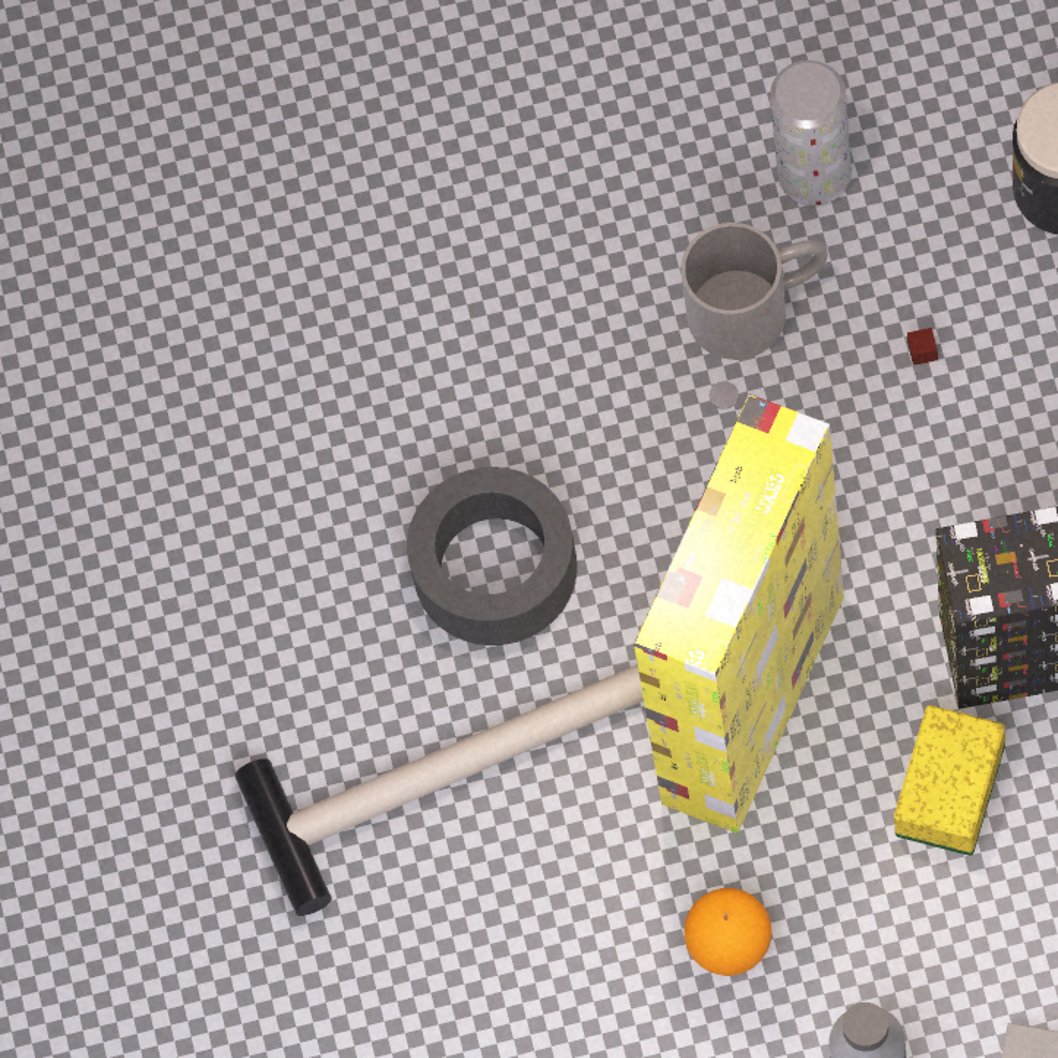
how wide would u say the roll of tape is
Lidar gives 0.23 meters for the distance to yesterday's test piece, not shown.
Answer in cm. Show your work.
Depth ≈ 431.9 cm
Opposite edges: (412, 572), (573, 540)
Size in the image = √((573 - 412)² + (572 - 540)²) = 164 px
Focal length ≈ 6240 px
True size = depth · size in the image / focal length = 431.9 · 164 / 6240 = 11.4 cm
